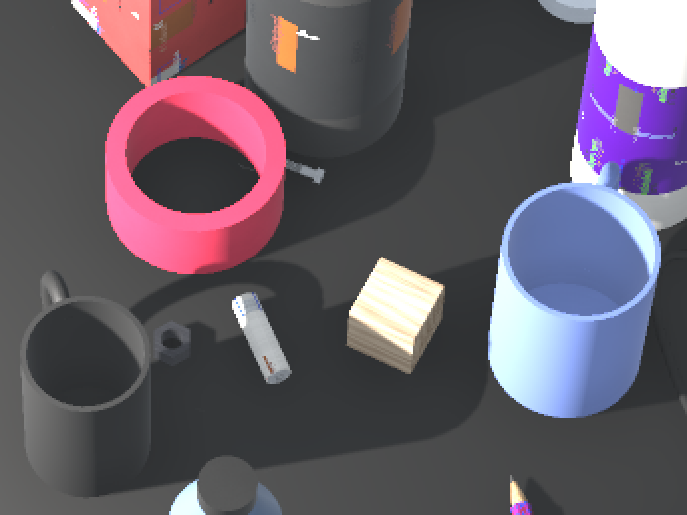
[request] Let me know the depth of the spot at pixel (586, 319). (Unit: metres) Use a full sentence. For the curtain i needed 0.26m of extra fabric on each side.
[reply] The camera is separated from the spot at pixel (586, 319) by 2.32m.
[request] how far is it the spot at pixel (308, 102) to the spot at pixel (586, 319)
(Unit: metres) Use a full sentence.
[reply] In the real scene, the spot at pixel (308, 102) and the spot at pixel (586, 319) are separated by 0.22m, point to point.
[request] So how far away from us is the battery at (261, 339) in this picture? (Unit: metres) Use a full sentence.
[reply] The distance between the lens and the battery at (261, 339) is 2.42m.
